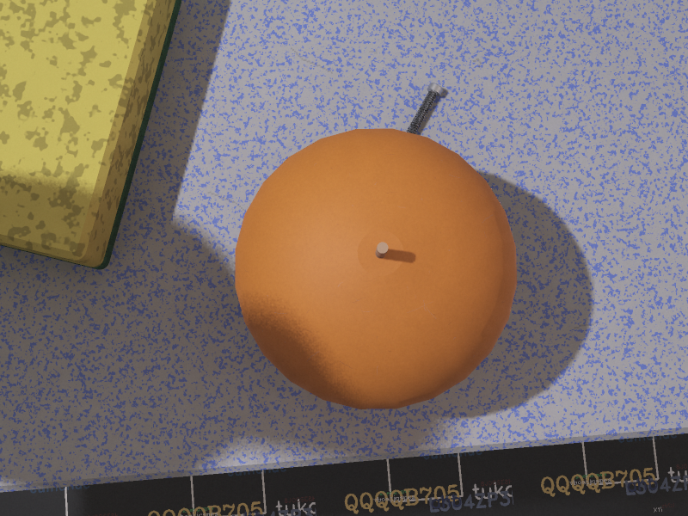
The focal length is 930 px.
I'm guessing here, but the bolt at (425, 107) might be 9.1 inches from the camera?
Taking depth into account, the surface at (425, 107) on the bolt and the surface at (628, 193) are 2.7 inches apart.
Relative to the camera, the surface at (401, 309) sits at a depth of 8.5 inches.
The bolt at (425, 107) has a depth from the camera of 11.3 inches.
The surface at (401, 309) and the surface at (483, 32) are 4.6 inches apart.
